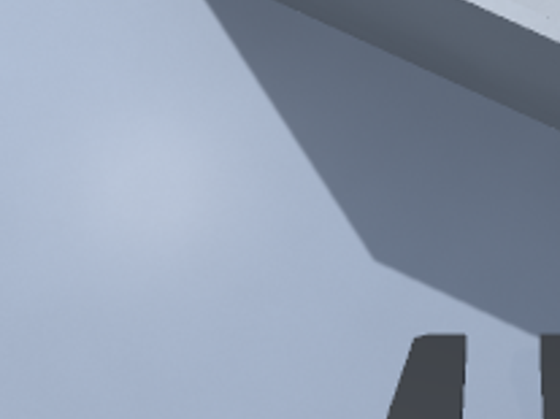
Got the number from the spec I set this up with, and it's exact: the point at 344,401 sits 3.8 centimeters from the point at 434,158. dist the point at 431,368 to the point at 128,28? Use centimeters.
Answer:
I get 7.8 centimeters.
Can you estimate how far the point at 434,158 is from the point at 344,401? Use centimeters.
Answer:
3.8 centimeters, as you mentioned.
